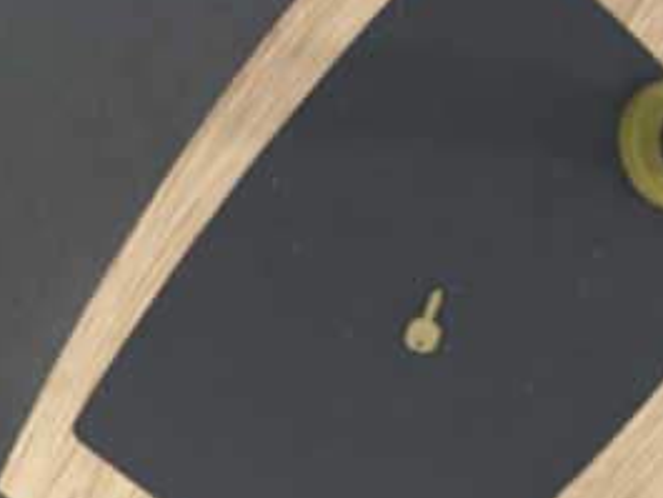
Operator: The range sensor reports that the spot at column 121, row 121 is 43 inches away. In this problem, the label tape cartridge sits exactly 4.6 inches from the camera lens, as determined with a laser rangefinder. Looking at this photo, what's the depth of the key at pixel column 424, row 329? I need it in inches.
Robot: About 14.4 inches.
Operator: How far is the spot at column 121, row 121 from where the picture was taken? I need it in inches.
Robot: 43 inches.
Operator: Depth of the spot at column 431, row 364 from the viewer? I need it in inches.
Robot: About 14.6 inches.
